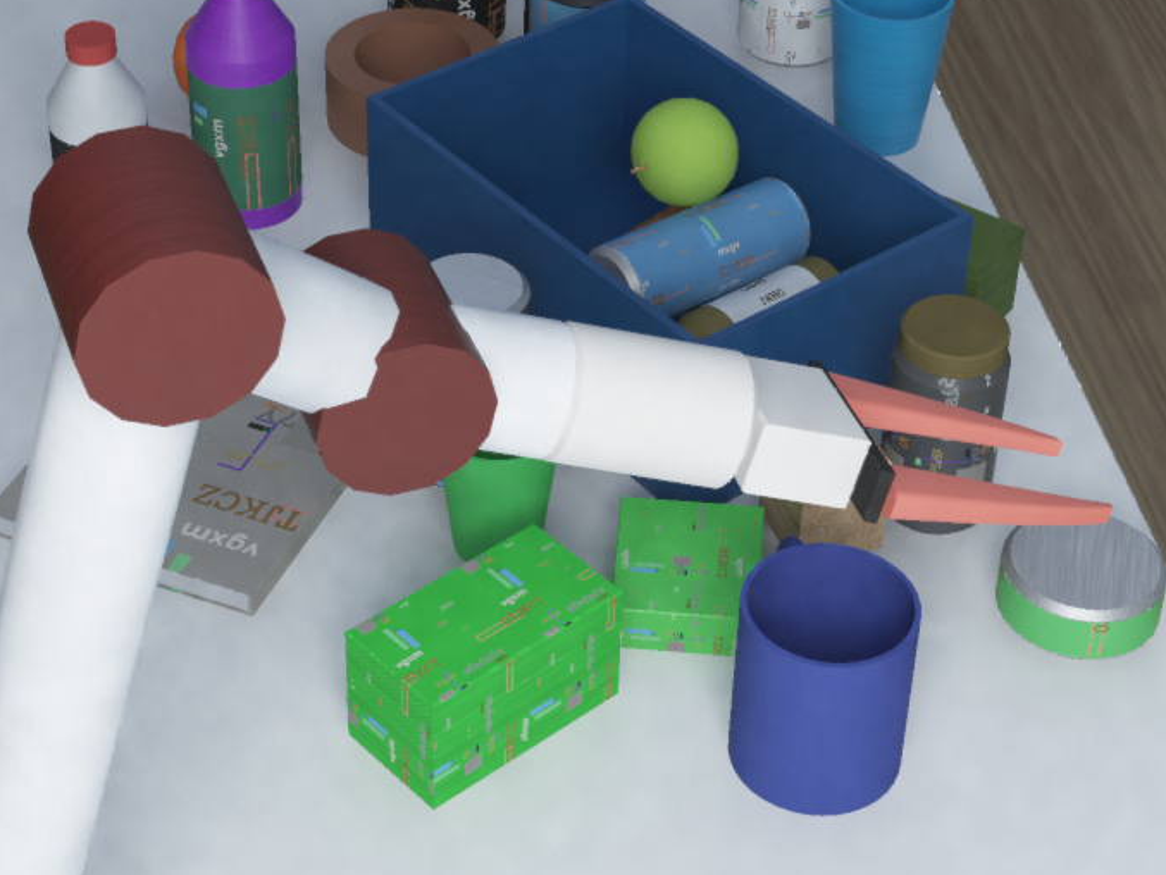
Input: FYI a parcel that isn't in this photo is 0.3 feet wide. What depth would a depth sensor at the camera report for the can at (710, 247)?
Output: Depth: 5.1 feet.
